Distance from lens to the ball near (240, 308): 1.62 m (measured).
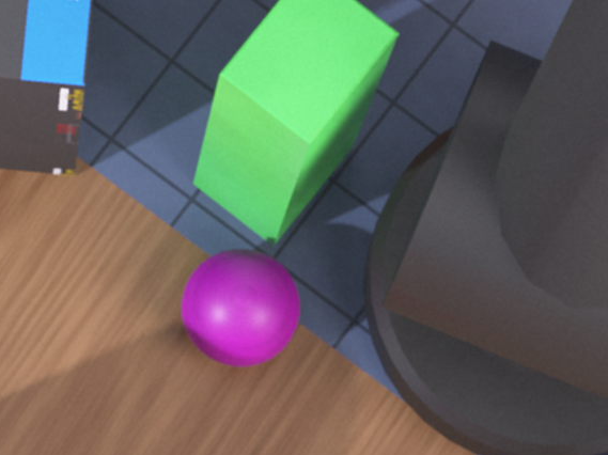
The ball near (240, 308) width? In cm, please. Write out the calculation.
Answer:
Distance from the camera = 162.0 cm (given)
Edge pixels: (182, 307), (299, 307)
Size in the image = 299 − 182 = 117 px
Focal length ≈ 4840 px
Real size = distance from the camera × size in the image ÷ focal length = 162.0 × 117 ÷ 4840 = 3.9 cm
